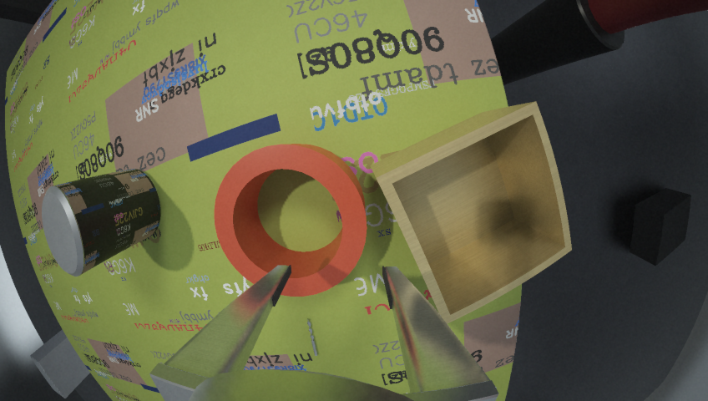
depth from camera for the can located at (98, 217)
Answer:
136 millimetres
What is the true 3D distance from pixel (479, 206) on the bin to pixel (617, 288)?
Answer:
1696 millimetres
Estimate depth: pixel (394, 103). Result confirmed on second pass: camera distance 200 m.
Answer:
That 200 m doesn't fit this picture. I'd estimate 197 millimetres.
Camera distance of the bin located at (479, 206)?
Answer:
210 millimetres
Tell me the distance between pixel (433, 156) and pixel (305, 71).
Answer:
129 millimetres
